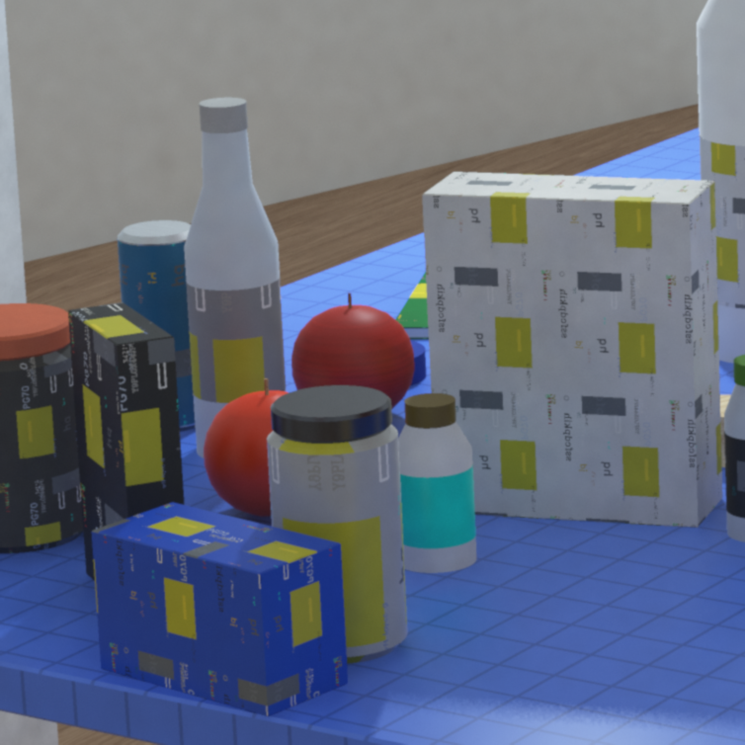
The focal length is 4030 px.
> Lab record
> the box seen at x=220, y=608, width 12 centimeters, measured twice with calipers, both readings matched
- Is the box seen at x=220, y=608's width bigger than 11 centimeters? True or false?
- true
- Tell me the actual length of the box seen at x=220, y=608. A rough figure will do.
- around 17 centimeters
